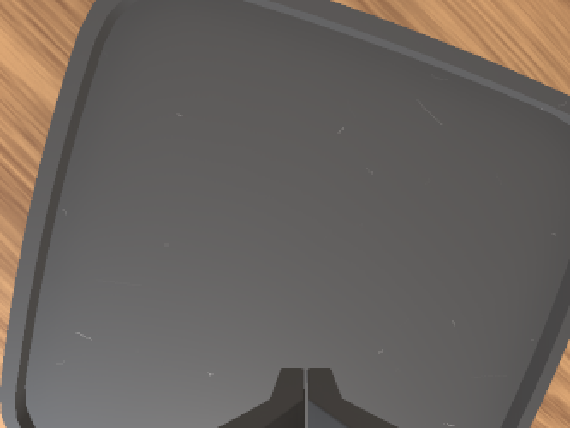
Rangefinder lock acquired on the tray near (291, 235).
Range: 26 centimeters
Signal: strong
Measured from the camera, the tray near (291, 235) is 26 centimeters away.
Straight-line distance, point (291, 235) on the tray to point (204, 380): 9.2 centimeters.
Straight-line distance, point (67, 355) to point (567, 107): 29.8 centimeters.
